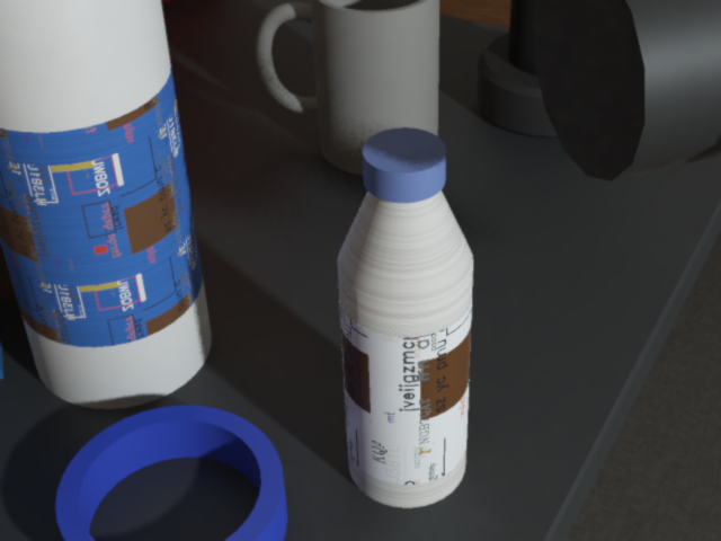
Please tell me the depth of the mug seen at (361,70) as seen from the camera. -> 65.6 centimetres
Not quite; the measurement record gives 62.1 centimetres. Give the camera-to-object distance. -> 62.1 centimetres
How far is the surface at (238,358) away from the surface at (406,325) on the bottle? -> 15.6 centimetres
